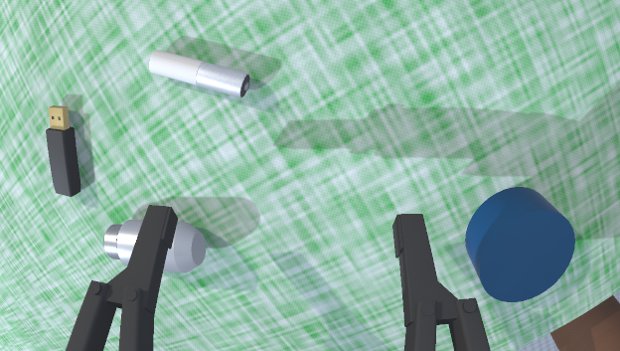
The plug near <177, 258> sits 15.5 cm from the camera.
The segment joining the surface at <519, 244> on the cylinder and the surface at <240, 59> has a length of 14 cm.
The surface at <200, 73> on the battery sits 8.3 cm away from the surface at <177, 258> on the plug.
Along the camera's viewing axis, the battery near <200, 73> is 13.8 cm out.
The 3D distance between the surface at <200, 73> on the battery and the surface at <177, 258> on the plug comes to 8.3 cm.
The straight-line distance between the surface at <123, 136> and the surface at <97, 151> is 2.1 cm.
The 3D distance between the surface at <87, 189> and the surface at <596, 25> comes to 27.5 cm.
